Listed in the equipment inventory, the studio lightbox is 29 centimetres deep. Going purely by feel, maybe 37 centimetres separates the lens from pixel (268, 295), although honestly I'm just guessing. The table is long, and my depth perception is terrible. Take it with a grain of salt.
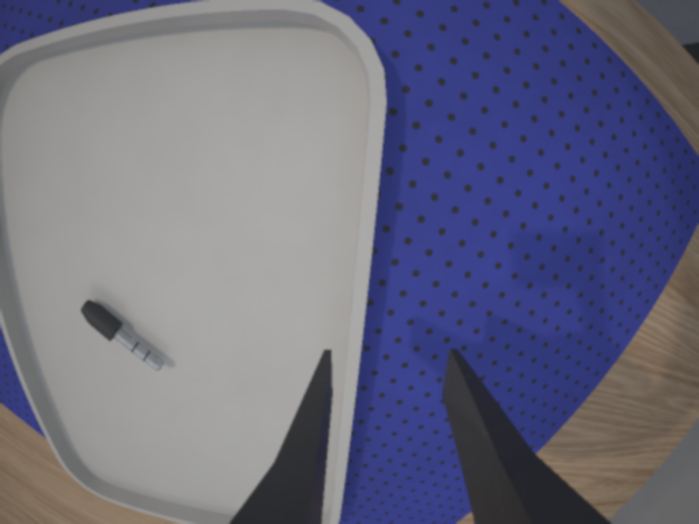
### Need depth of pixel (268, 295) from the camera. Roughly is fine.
~16 centimetres

